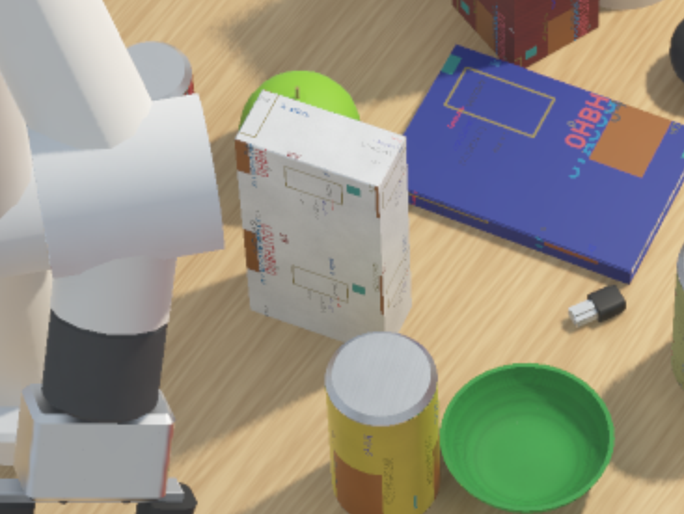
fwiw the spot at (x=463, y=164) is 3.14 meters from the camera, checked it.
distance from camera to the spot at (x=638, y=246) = 3.09 meters
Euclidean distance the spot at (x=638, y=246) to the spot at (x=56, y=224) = 0.75 meters
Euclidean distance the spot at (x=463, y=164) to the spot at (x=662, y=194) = 0.17 meters
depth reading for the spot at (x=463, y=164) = 3.14 meters
